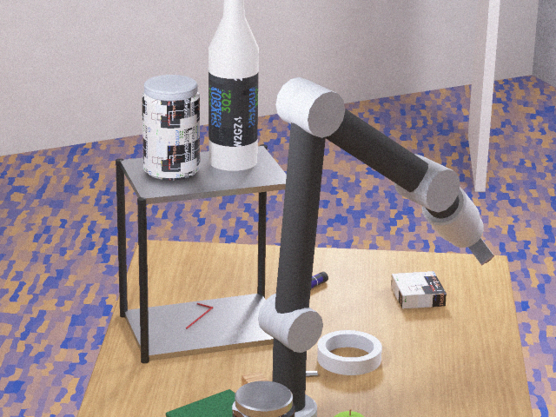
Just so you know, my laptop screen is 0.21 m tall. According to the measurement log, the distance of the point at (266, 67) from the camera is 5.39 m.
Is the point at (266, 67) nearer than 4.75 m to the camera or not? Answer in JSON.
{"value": false}
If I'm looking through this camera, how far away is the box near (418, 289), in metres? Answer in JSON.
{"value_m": 2.58}
